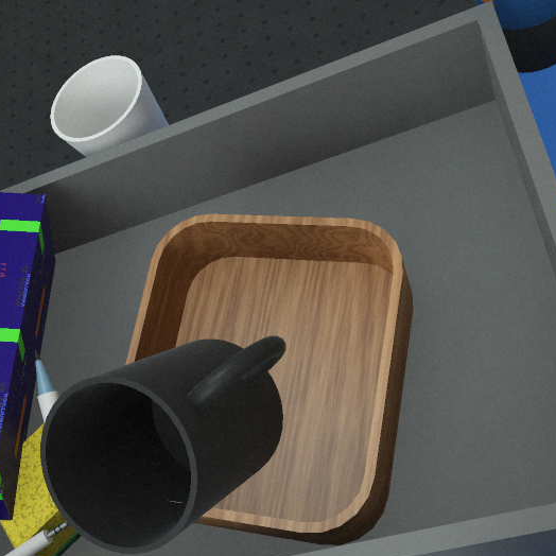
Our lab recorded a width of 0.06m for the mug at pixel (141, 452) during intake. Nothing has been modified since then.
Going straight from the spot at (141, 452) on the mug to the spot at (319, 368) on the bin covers 0.09m.
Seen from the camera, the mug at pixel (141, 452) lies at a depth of 0.35m.
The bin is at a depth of 0.37m.
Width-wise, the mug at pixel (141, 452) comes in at 0.06m.
